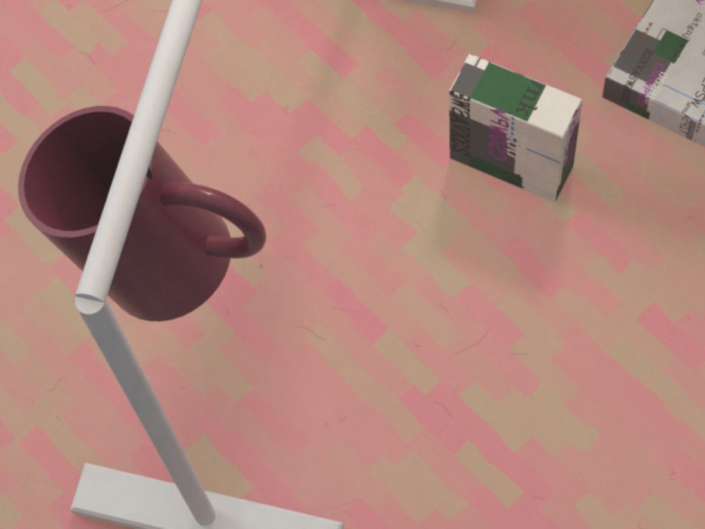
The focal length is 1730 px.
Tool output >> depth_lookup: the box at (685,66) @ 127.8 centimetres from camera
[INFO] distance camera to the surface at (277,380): 123.6 centimetres.
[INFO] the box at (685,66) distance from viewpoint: 127.8 centimetres.
